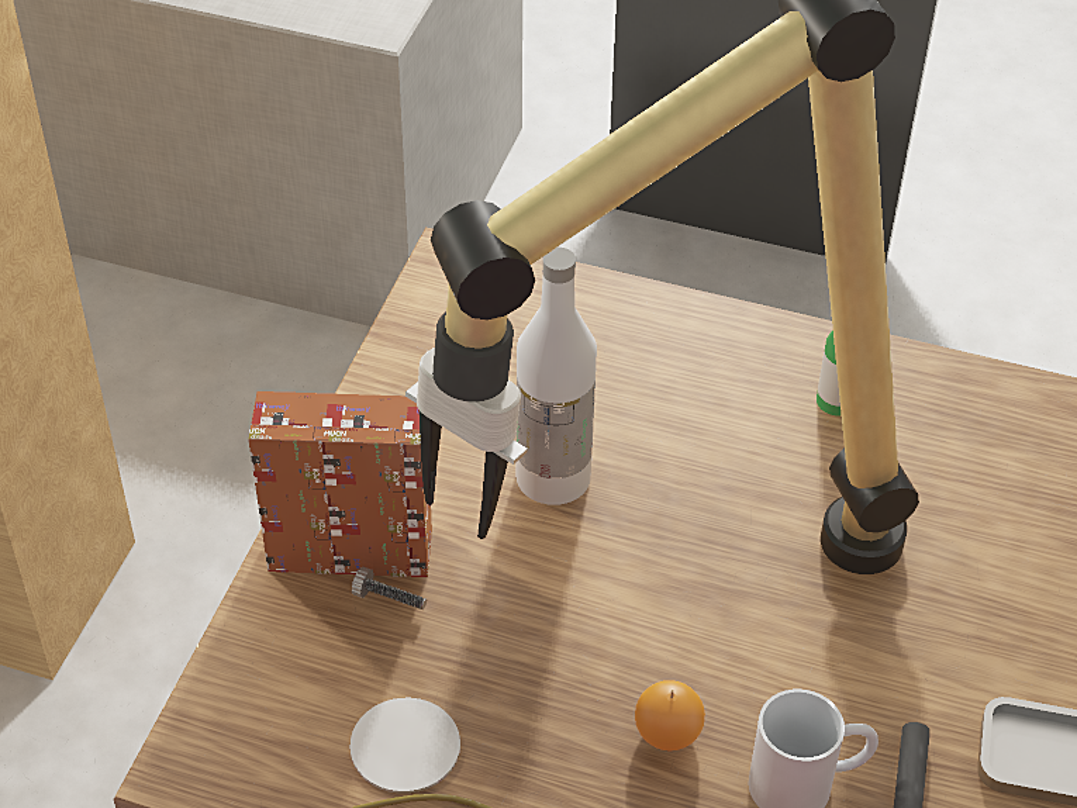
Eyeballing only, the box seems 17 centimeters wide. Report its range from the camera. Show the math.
Physical size: about 15.5 cm
Edges: (255, 481), (423, 486)
Size in the image = sqrt((423 - 255)^2 + (486 - 481)^2) = 168 px
Focal length: about 1970 px
Depth = focal length * physical size / size in the image = 1970 * 15.5 / 168 = 181.8 cm
